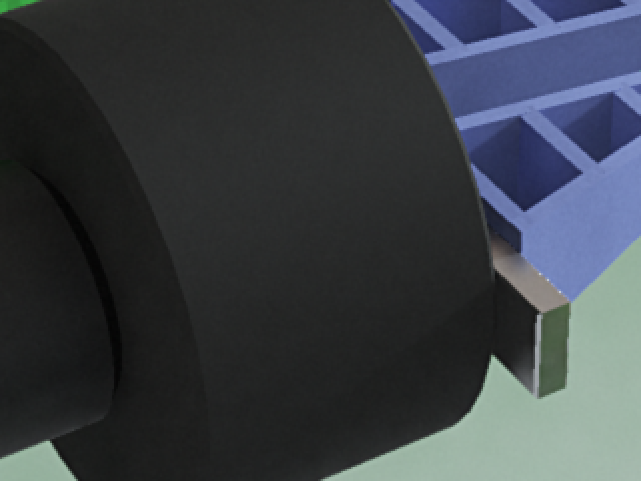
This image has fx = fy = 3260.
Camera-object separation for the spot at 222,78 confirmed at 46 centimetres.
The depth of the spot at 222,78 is 46 centimetres.
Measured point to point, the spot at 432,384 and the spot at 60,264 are 5.8 centimetres apart.
